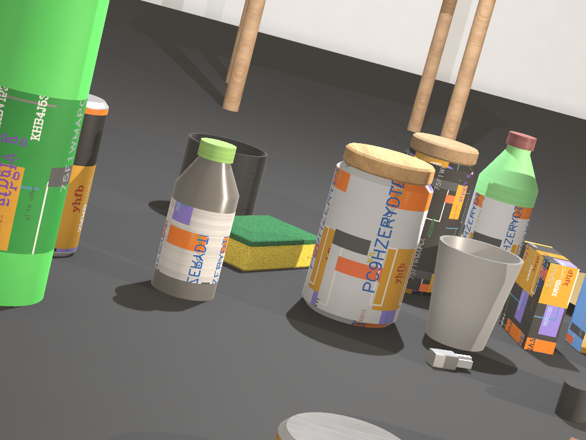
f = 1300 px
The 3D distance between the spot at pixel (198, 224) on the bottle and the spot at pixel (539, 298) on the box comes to 33 centimeters.
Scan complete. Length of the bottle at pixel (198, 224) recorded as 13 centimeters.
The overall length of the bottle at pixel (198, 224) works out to 13 centimeters.
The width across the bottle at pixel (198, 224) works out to 5 centimeters.
